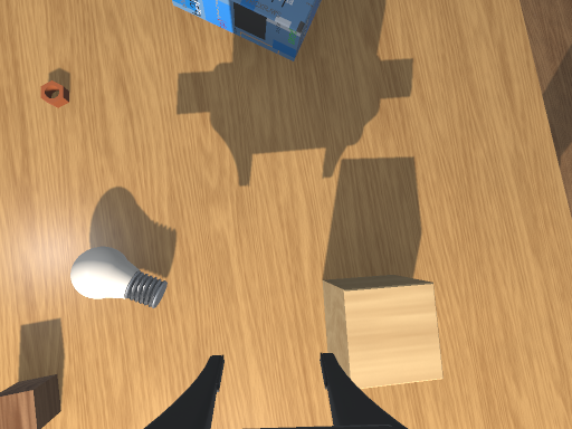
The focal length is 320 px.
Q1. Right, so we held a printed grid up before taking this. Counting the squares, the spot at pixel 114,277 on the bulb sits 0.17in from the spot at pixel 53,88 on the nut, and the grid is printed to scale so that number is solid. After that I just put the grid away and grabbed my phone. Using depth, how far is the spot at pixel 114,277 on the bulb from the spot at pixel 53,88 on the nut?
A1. Roughly 5in. The 0.17in figure must have the wrong number or unit.

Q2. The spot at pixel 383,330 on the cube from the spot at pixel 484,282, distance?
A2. 4.3in.

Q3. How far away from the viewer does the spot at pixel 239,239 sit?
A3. 8.1in.

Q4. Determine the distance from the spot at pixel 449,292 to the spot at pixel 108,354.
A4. 8.7in.

